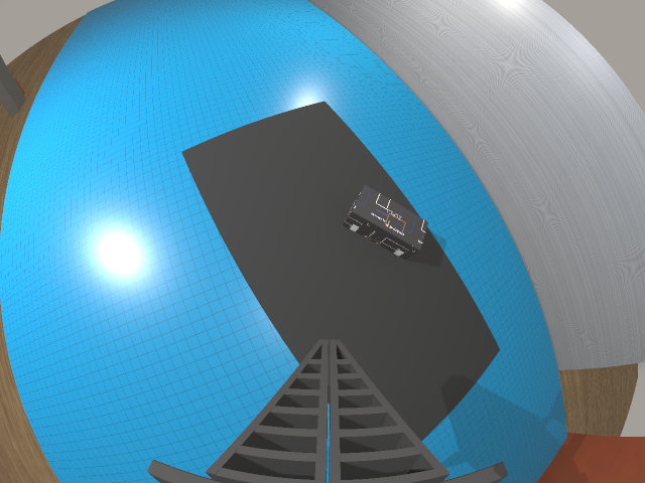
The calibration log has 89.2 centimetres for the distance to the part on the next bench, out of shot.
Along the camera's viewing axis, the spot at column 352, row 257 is 27.3 centimetres out.
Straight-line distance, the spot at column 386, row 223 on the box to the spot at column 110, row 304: 30.8 centimetres.
